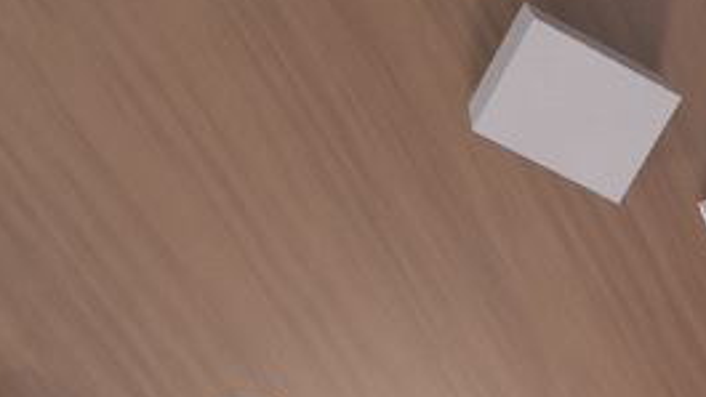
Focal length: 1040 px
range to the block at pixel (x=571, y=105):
0.243m
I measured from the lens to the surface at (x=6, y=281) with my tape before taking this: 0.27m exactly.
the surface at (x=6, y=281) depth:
0.27m
